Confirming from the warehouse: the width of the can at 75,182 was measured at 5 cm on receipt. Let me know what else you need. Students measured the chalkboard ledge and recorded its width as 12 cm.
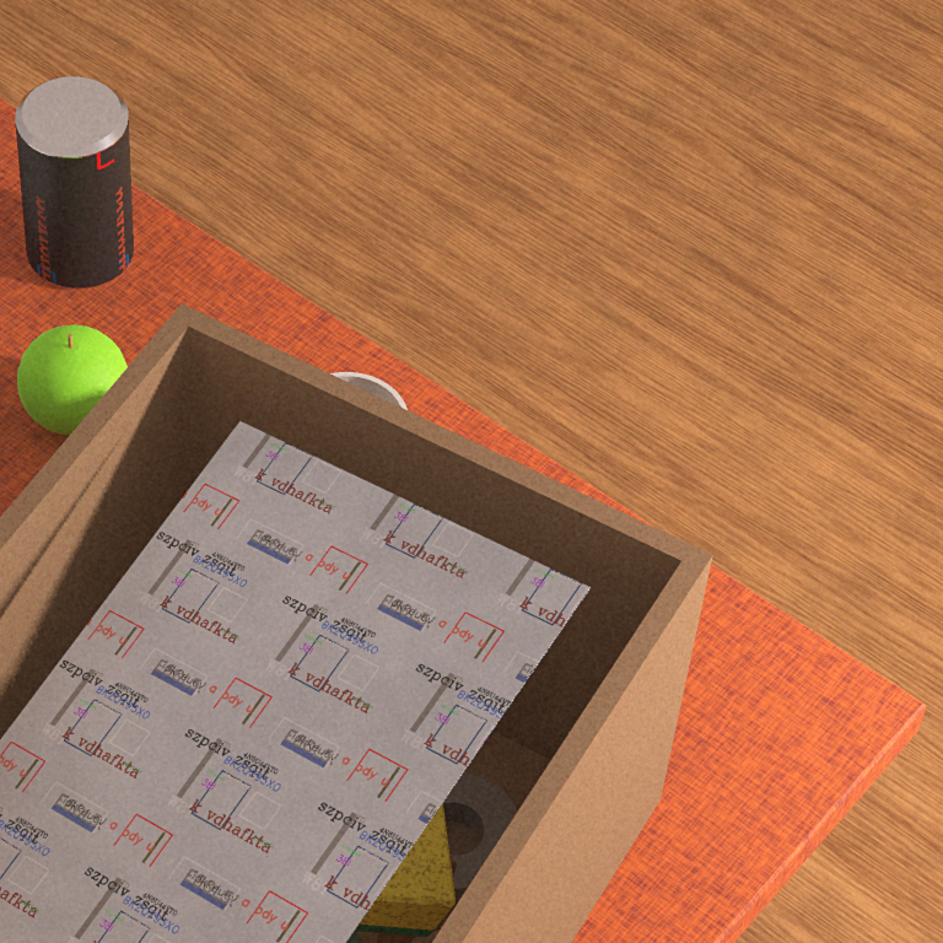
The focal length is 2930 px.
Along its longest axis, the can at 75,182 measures 10 cm.
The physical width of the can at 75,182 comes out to 5 cm.
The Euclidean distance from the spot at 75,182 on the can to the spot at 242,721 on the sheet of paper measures 36 cm.
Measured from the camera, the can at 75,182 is 133 cm away.
